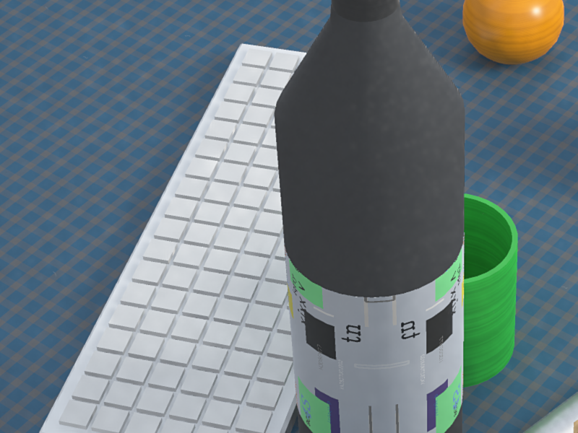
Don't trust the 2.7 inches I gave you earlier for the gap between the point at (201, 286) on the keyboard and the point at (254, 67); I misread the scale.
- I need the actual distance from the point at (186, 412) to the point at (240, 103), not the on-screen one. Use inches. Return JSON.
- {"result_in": 10.5}
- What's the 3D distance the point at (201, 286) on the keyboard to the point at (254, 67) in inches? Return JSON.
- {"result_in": 8.2}
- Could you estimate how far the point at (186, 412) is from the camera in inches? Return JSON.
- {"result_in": 41.1}
